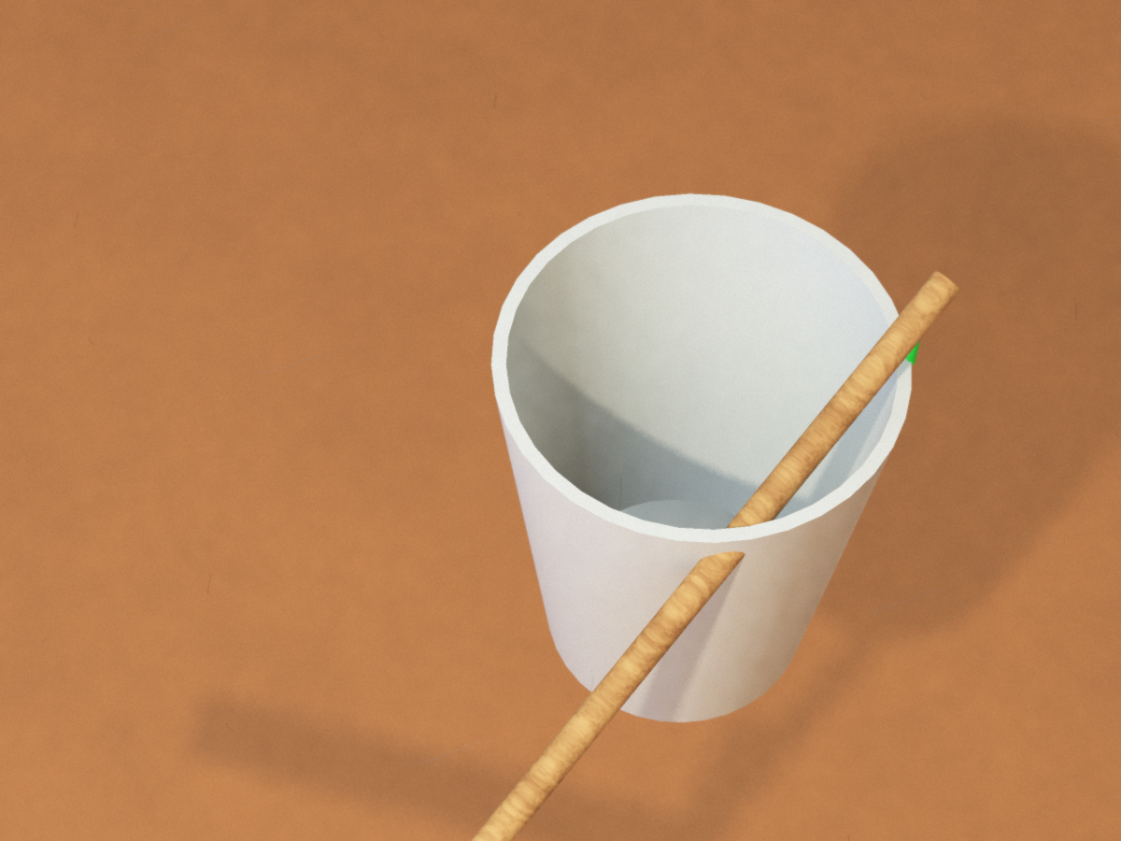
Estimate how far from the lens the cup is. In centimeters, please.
67.4
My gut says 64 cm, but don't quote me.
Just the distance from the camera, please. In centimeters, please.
67.4
